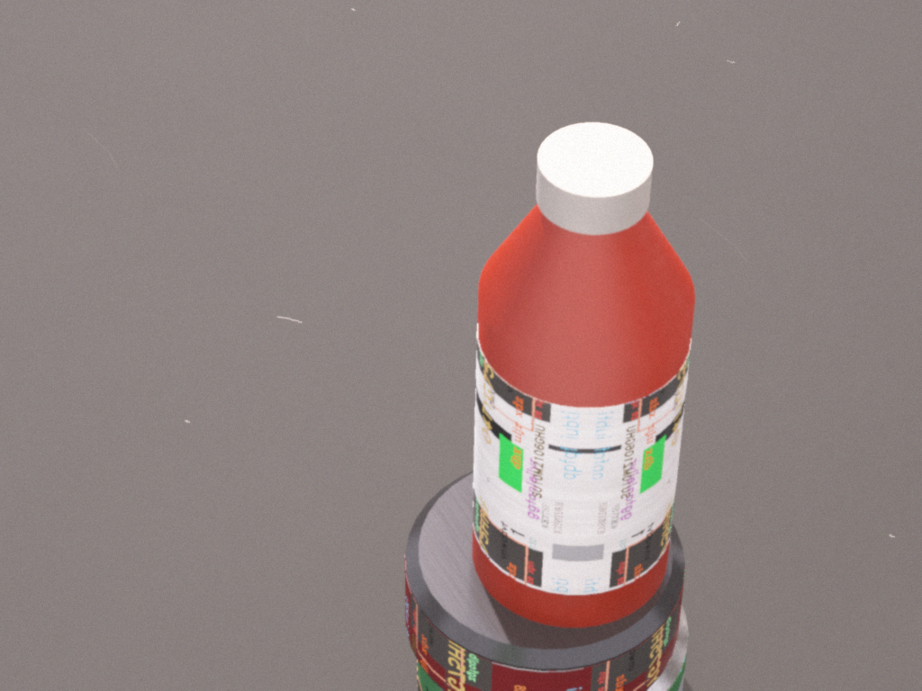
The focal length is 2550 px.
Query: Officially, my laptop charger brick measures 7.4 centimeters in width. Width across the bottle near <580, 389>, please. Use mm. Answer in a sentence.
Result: It's about 58mm across.
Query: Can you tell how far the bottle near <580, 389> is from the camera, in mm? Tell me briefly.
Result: 680mm or so.
